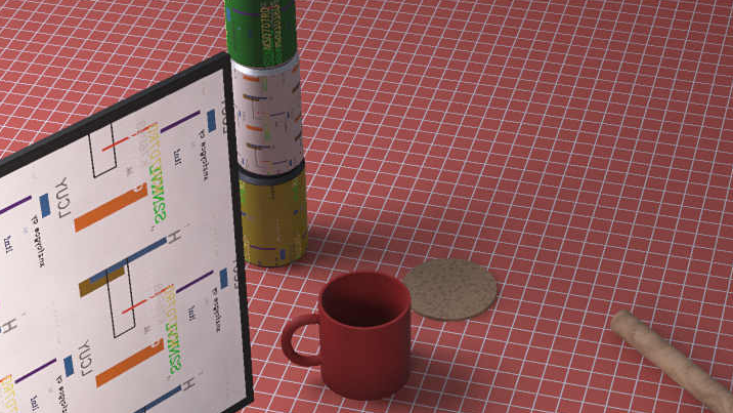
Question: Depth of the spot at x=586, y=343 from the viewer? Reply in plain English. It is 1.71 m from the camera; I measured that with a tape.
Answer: It's 1.71 m.

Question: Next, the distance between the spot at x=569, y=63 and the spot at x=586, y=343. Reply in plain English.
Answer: I get 0.46 m.

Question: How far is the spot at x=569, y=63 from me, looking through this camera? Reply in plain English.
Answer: It's 2.08 m away.

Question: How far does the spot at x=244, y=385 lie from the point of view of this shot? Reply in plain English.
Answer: It's 1.52 m away.

